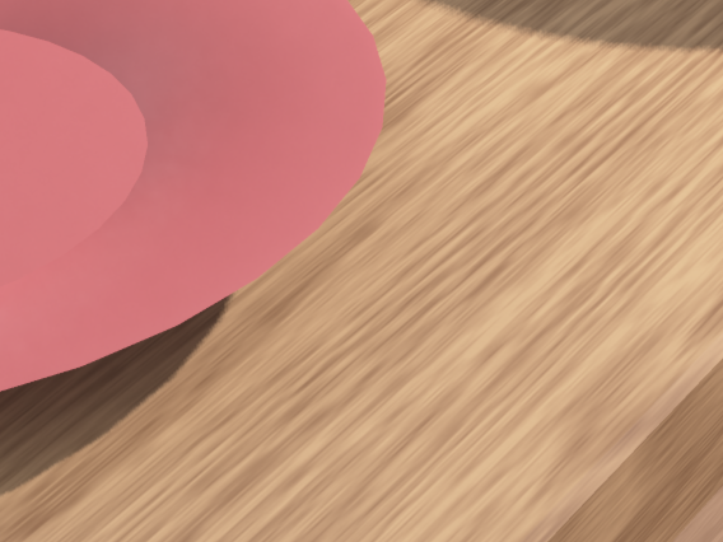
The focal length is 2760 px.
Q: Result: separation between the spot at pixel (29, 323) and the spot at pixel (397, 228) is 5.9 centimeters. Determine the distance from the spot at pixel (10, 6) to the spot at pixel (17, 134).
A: 3.9 centimeters
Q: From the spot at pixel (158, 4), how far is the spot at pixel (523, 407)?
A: 11.3 centimeters
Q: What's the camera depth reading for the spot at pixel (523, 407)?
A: 34.1 centimeters
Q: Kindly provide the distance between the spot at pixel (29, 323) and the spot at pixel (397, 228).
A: 5.9 centimeters
